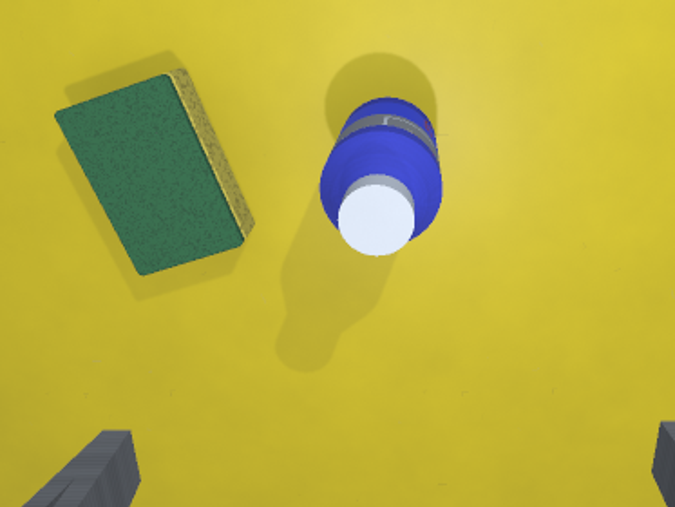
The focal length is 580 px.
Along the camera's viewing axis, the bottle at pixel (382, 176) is 23 cm out.
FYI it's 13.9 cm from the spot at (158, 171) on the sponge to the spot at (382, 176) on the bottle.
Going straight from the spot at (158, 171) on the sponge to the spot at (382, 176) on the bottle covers 13.9 cm.
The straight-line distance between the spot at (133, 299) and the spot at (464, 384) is 21.3 cm.
